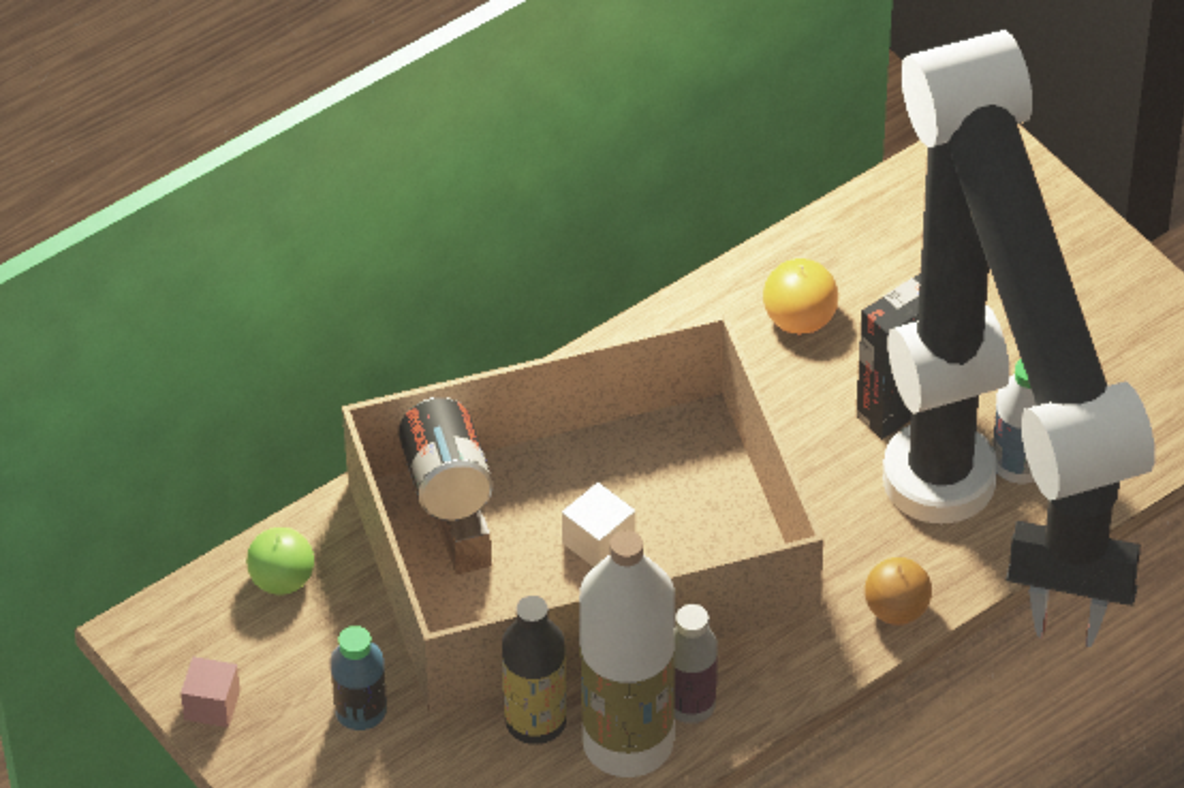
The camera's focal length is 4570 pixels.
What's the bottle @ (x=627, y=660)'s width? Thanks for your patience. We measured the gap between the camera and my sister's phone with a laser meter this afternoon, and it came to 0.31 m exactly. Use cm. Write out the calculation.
Depth ≈ 425.6 cm
Edge pixels: (582, 653), (674, 653)
Size in the image = 674 - 582 = 92 px
Physical size = depth × size in the image / focal length = 425.6 × 92 / 4570 = 8.6 cm
